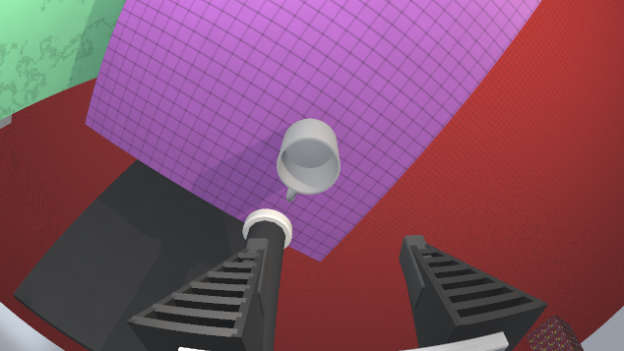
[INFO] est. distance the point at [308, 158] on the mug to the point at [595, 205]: 2044 mm
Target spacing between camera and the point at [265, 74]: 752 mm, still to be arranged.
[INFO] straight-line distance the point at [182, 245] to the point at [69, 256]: 336 mm
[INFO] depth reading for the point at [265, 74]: 415 mm
